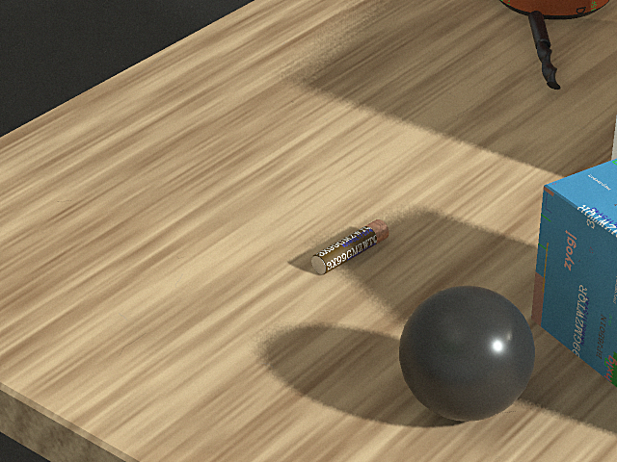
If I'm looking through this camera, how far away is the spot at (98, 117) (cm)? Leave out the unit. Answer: 92.4
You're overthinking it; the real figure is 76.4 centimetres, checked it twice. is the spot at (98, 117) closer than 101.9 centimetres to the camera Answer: Yep.
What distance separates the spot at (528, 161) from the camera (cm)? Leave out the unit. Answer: 73.3
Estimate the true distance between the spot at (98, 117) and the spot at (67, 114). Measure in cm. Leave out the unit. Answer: 1.5
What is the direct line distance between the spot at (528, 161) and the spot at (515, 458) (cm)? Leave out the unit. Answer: 19.5
